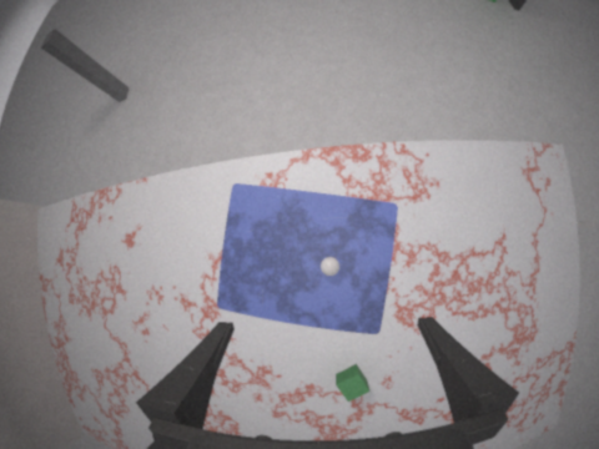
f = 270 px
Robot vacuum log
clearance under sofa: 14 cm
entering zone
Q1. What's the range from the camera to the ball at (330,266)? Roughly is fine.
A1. 36 cm

